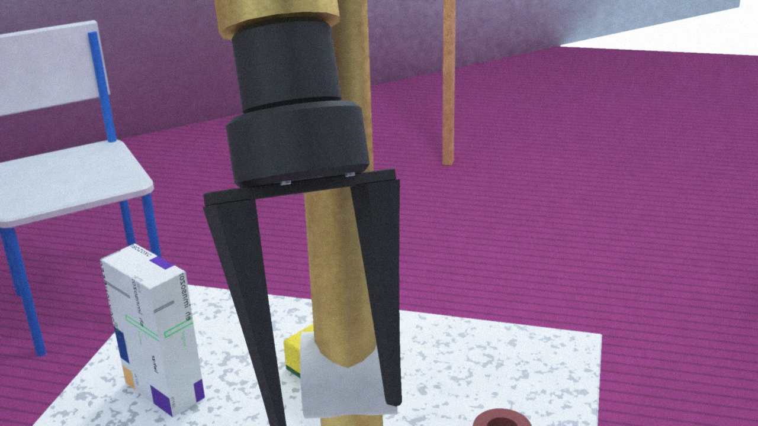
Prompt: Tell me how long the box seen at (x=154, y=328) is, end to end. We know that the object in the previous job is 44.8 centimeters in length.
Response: 18.6 centimeters

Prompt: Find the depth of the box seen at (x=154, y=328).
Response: 87.9 centimeters

